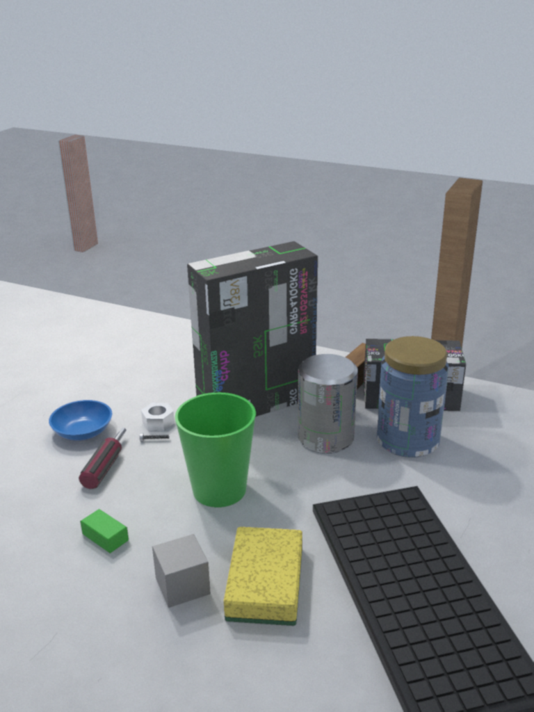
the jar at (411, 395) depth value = 0.944 metres
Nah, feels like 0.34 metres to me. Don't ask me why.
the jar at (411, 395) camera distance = 0.944 metres
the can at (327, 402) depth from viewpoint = 0.963 metres
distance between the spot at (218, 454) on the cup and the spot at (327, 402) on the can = 0.168 metres
